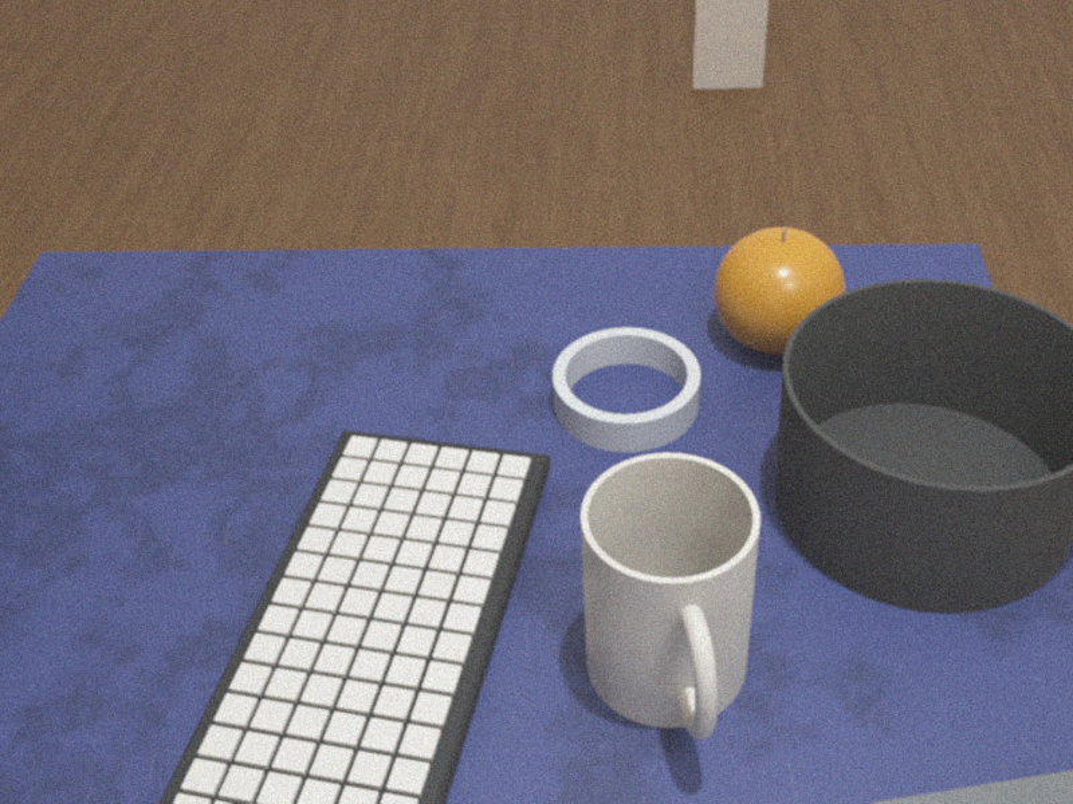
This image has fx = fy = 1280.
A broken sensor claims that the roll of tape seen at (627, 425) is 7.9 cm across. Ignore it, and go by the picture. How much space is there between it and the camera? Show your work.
Real span ≈ 8.8 cm
Edges: (554, 390), (699, 390)
Span in the image = 699 − 554 = 145 px
Depth = focal length × real span / span in the image = 1280 × 8.8 / 145 = 77.7 cm
